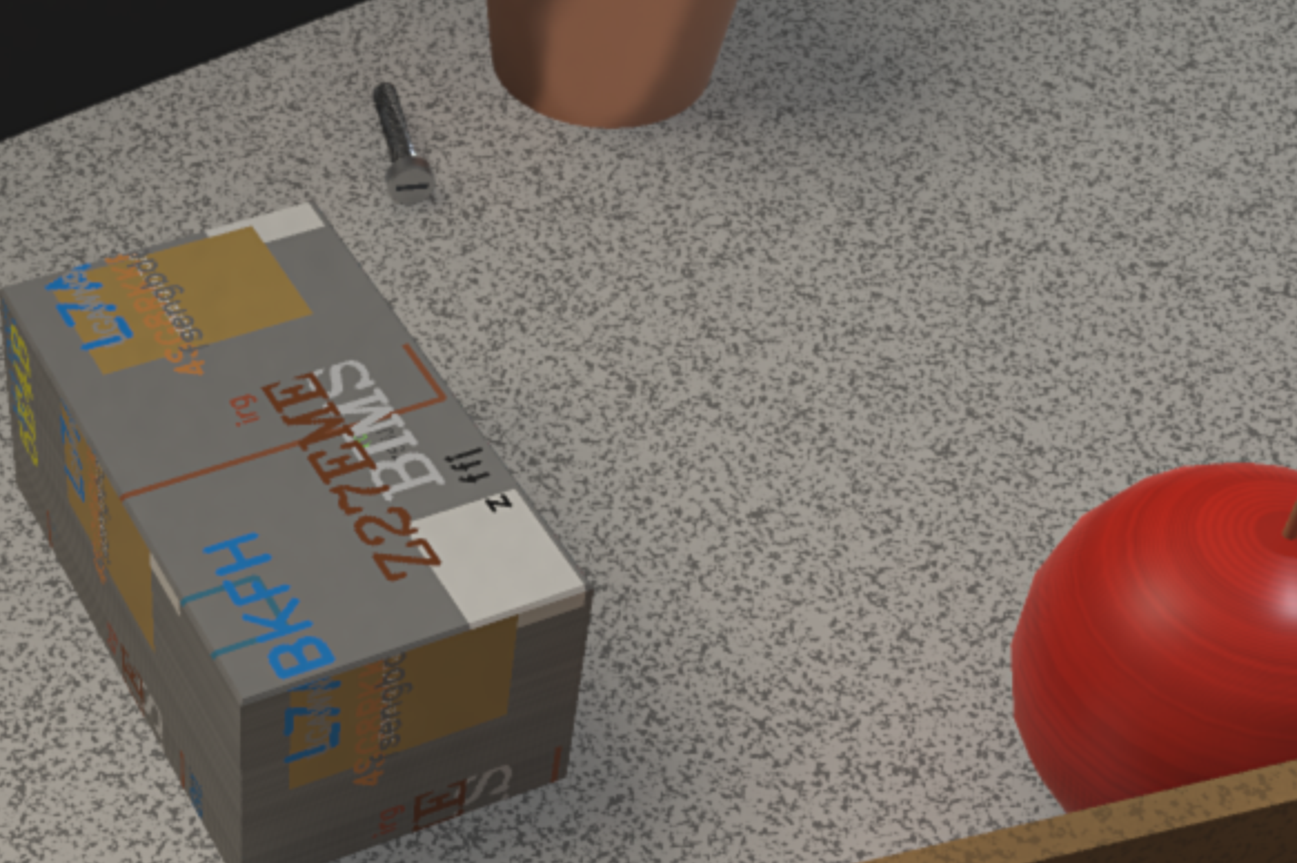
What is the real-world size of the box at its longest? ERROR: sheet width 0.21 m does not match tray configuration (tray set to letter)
Roughly 0.128 m
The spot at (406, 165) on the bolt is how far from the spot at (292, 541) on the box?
Roughly 0.171 m
